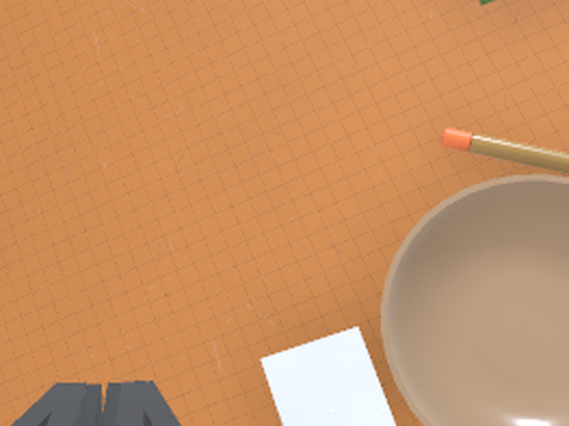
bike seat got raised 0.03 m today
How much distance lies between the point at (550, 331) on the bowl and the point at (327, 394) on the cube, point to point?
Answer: 0.114 m
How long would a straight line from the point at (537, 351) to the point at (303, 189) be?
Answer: 0.135 m
